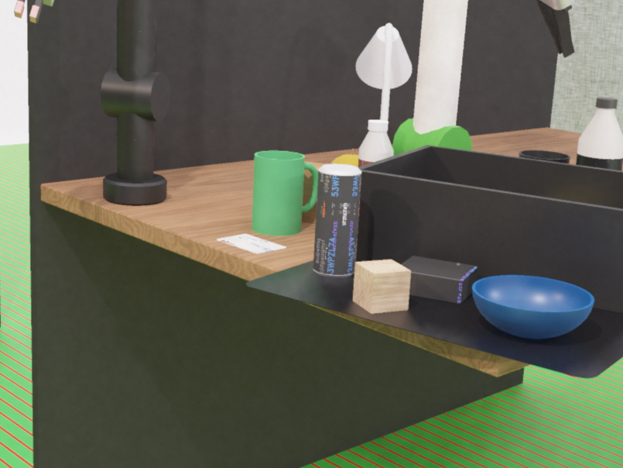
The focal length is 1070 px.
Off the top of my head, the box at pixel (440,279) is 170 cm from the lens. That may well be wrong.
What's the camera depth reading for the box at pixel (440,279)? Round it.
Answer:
about 124 cm
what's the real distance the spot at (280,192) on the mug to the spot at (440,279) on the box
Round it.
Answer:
about 33 cm
